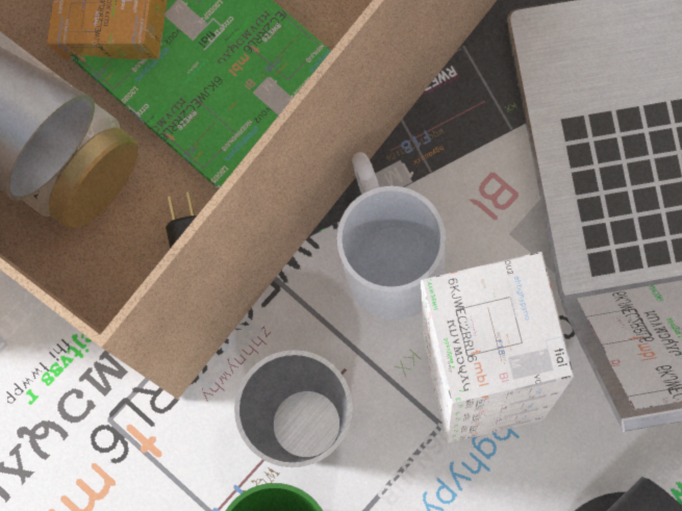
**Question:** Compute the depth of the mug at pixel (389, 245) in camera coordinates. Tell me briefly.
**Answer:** The camera is 96 cm from the mug at pixel (389, 245).

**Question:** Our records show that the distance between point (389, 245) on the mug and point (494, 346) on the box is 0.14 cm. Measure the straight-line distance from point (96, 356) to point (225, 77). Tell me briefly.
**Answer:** Somewhere around 20.8 cm.

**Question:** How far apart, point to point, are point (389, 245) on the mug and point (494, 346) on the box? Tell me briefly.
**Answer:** Roughly 24.3 cm. The 0.14 cm figure must have the wrong number or unit.

